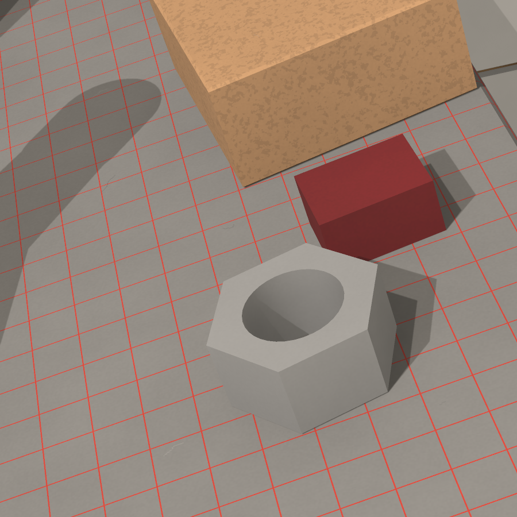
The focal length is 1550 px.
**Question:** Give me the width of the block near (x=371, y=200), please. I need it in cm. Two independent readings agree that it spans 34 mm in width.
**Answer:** 3.4

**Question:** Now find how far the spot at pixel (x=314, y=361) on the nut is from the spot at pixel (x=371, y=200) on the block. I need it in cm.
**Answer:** 6

